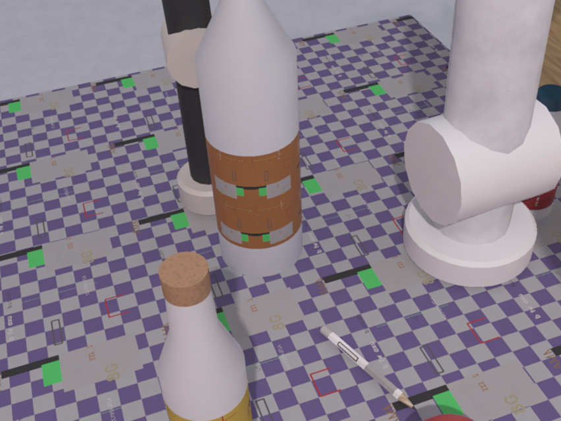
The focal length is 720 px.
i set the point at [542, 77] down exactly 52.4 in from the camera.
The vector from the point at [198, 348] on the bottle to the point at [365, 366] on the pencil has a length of 10.5 in.
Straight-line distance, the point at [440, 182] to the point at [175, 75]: 12.3 in.
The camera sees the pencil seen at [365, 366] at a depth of 29.2 in.
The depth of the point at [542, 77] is 52.4 in.
